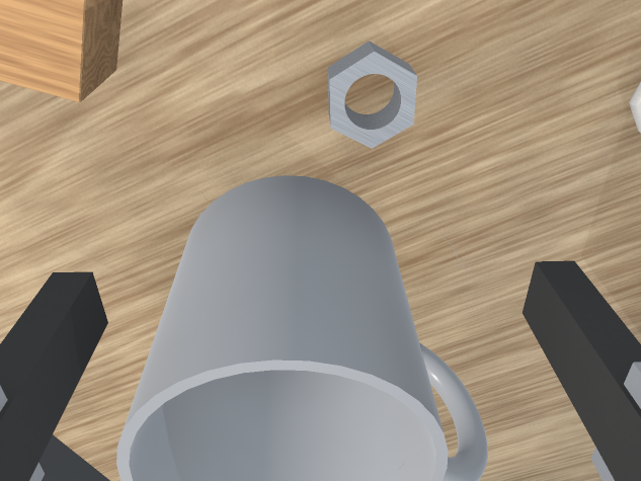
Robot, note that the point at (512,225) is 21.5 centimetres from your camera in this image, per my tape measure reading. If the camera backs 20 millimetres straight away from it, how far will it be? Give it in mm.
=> That comes to 235 millimetres.
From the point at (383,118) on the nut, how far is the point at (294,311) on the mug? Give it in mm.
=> It comes to 82 millimetres.
